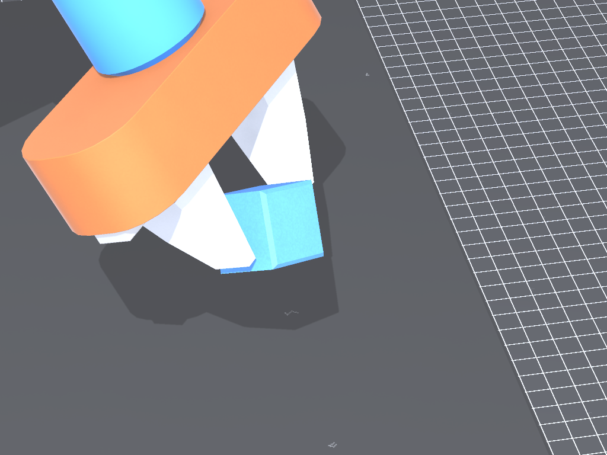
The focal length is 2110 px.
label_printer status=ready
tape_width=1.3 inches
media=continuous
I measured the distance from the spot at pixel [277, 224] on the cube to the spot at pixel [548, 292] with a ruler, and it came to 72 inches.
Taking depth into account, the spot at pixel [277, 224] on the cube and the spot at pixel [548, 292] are 72 inches apart.
